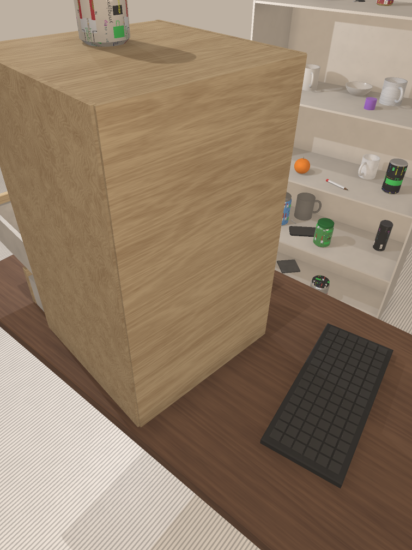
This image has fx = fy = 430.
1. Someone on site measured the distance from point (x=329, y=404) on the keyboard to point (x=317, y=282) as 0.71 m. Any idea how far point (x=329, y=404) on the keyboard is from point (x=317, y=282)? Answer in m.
0.71
